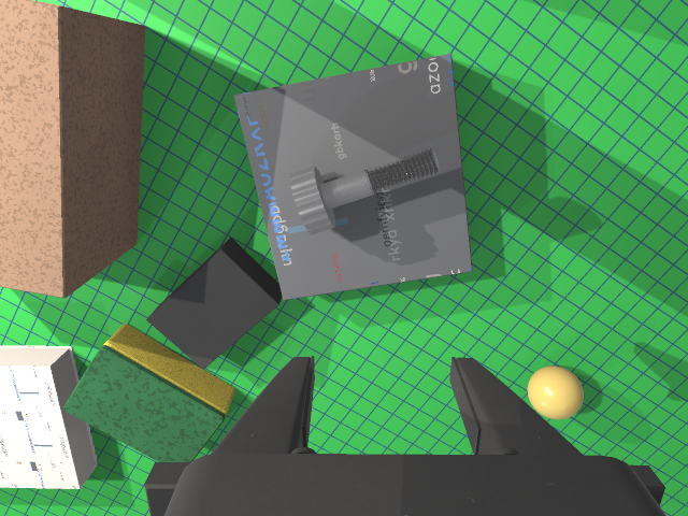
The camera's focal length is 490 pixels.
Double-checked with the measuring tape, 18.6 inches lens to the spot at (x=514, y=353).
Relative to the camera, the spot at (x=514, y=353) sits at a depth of 18.6 inches.
